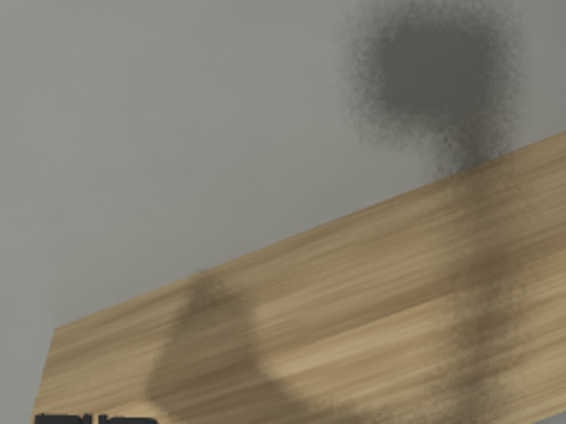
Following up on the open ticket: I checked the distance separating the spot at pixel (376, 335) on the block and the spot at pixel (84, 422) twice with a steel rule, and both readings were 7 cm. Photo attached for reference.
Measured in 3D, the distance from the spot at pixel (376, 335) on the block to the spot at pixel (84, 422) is 7 cm.
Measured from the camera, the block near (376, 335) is 14 cm away.
